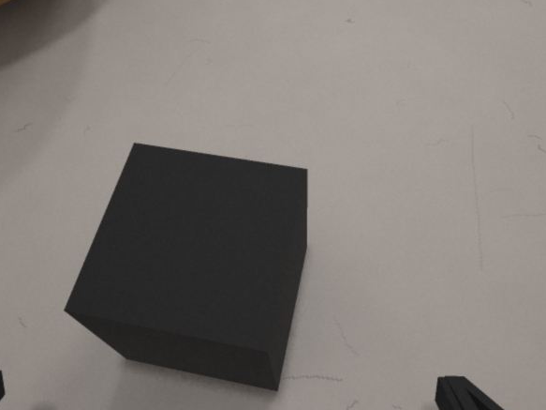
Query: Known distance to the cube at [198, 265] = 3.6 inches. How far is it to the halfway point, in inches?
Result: 1.8 inches.
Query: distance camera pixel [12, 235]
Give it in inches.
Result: 5.4 inches.
